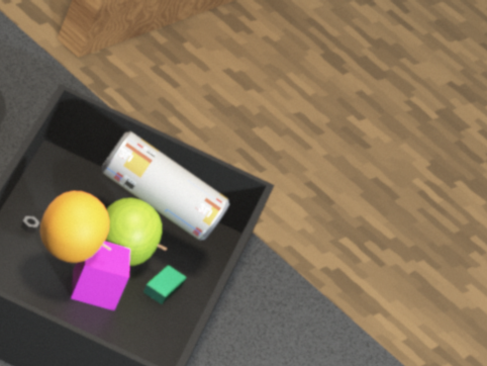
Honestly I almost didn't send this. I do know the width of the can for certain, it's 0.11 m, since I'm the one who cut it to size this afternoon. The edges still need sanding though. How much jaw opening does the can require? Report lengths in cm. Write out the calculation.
Real size = 11.0 cm (from the question)
Answer: 11.0 cm
